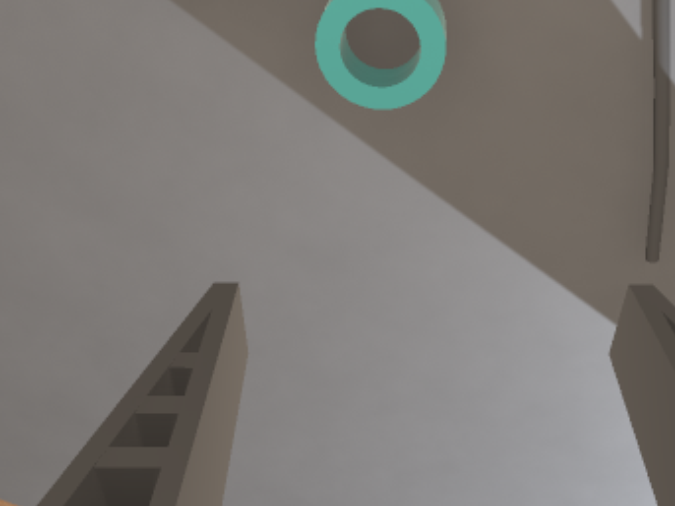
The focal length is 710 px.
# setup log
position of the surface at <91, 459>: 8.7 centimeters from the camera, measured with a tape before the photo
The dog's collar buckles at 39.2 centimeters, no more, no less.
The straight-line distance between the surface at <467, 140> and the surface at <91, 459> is 27.6 centimeters.
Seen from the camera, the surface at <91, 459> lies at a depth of 8.7 centimeters.
